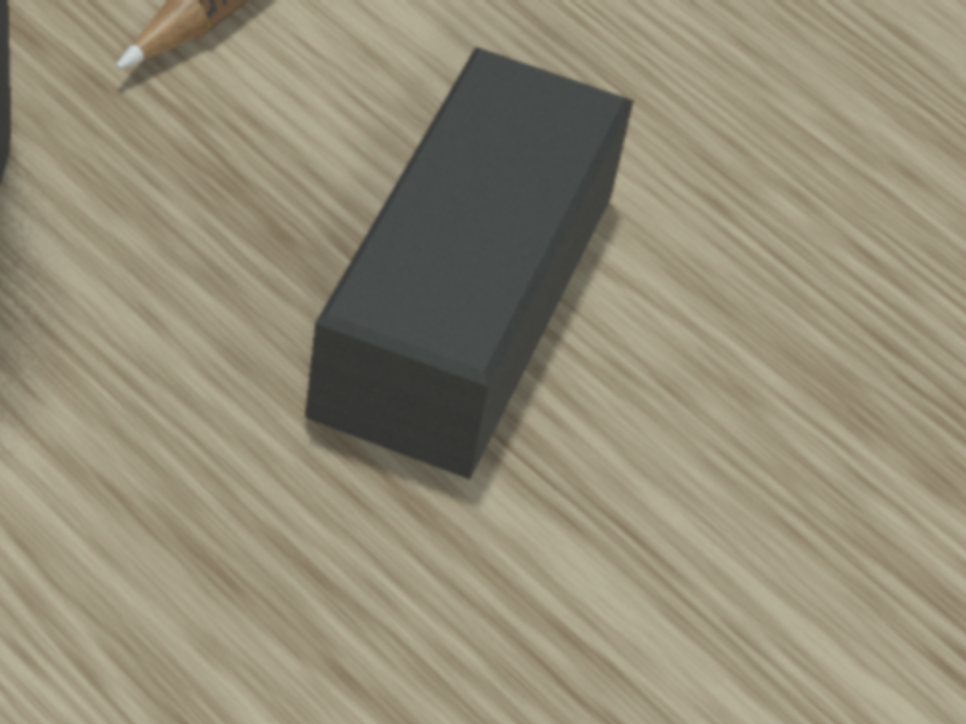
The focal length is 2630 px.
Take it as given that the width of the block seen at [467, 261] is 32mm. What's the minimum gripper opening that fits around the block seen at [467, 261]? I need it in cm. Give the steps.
True size: about 3.2 cm (your figure)
No estimate is needed, so the answer is 3.2 cm.
